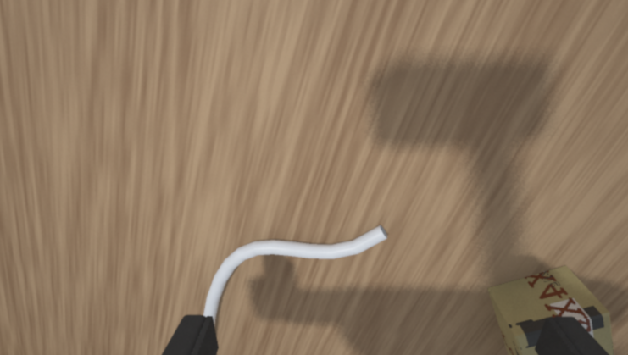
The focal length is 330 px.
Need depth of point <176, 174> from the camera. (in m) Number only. 0.141
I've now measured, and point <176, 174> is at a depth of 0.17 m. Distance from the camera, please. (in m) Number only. 0.17
